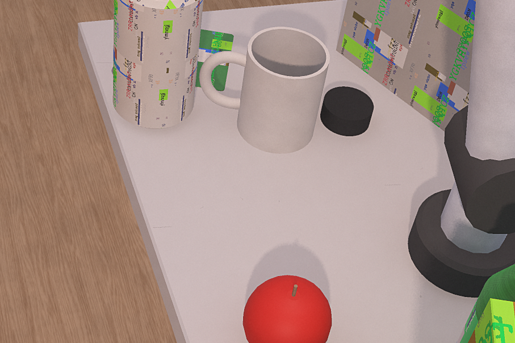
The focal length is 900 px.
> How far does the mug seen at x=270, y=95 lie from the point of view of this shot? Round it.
Looks like 73 centimetres.
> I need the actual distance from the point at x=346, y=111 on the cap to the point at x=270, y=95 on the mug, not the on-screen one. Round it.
roughly 9 centimetres
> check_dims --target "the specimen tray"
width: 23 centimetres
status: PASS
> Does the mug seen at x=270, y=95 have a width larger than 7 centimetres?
Yes.
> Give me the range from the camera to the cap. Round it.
I'd say 80 centimetres.
